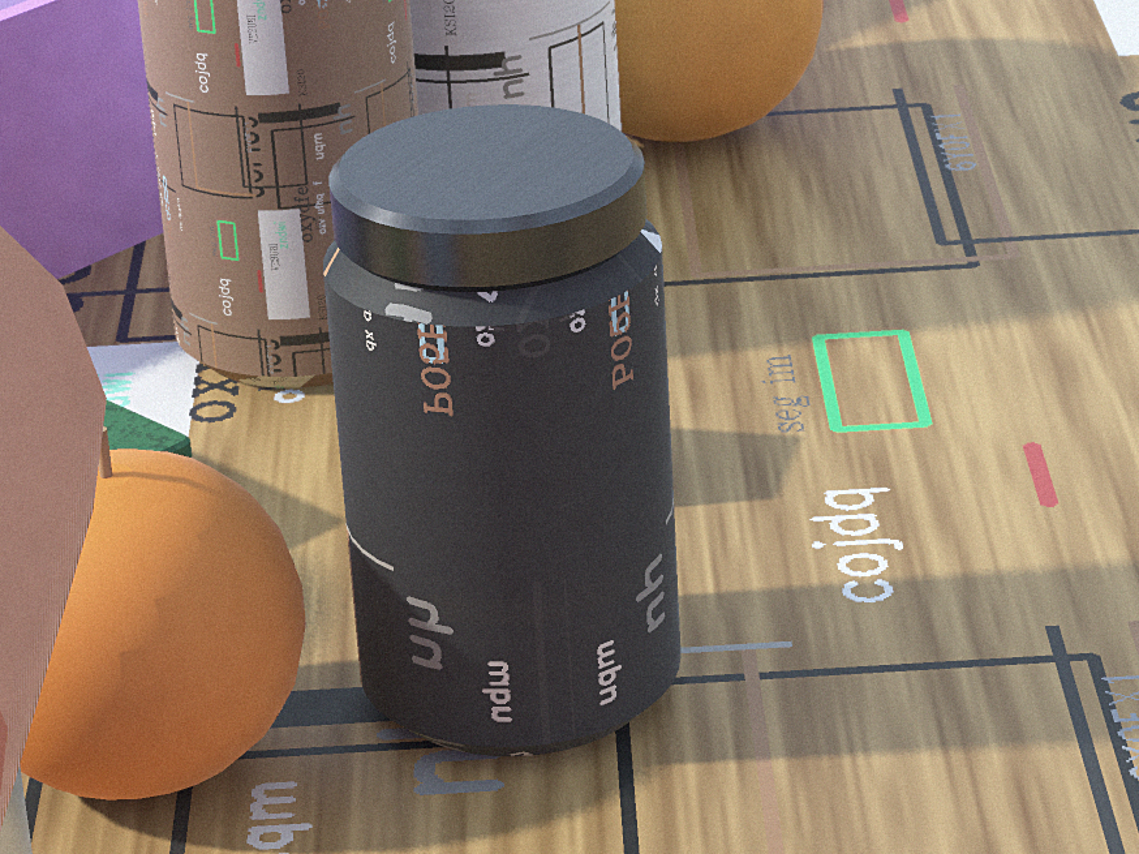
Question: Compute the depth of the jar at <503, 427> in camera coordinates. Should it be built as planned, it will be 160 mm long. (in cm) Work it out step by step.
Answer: True size ≈ 13.1 cm
Opposite edges: (478, 106), (537, 754)
Size in the image = √((537 - 478)² + (754 - 106)²) = 651 px
Focal length ≈ 3680 px
Depth = focal length · true size / size in the image = 3680 · 13.1 / 651 = 74.1 cm
